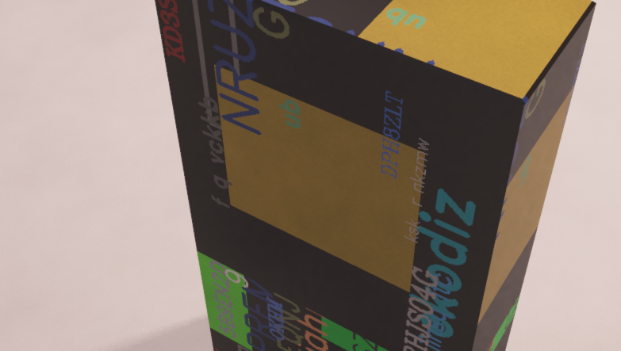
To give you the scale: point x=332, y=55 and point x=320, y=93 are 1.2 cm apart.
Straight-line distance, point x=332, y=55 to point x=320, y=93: 1.2 cm.
